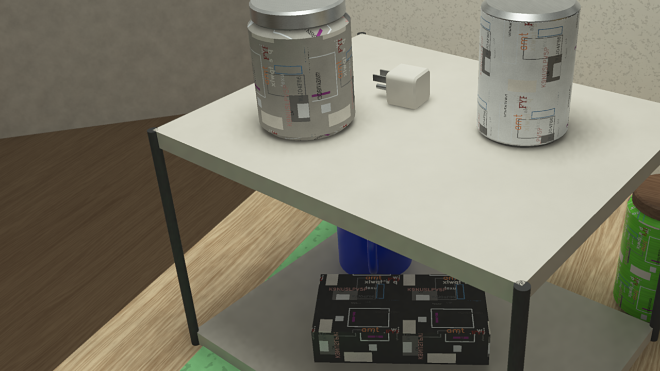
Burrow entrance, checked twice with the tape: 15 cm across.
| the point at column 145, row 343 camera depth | 81 cm. |
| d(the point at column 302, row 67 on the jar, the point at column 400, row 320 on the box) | 27 cm. |
